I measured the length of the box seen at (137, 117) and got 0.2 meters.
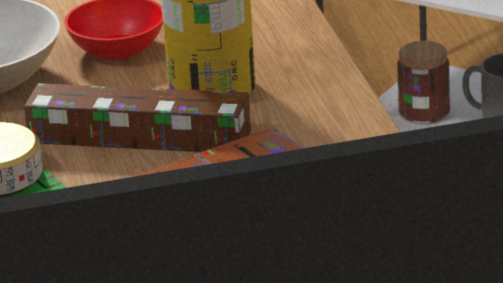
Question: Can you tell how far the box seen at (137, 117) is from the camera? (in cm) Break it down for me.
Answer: Real size = 20.0 cm (your figure)
Endpoints: (24, 113), (250, 123)
Size in pixels = √((250 − 24)² + (123 − 113)²) = 226 px
Focal length ≈ 2420 px
Depth = focal length × real size / size in pixels = 2420 × 20.0 / 226 = 214.2 cm
